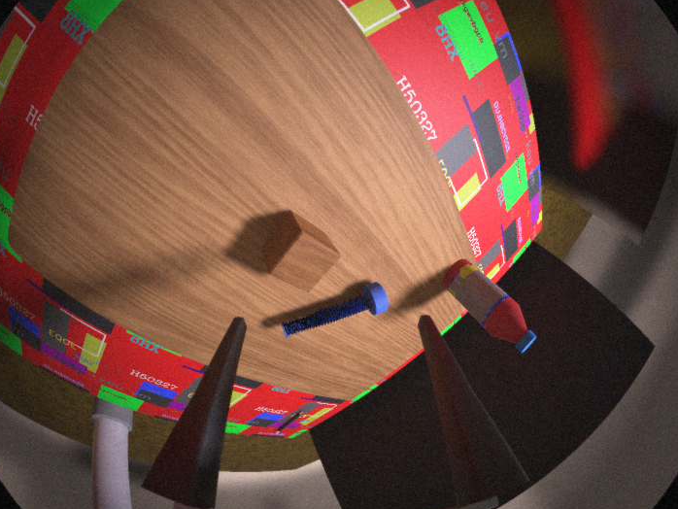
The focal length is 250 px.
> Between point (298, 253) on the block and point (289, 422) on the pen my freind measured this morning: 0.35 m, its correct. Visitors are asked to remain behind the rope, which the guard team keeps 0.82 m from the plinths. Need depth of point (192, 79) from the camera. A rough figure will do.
approx. 0.1 m
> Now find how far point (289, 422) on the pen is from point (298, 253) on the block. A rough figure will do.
0.35 m
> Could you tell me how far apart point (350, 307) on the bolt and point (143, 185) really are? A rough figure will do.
approx. 0.18 m
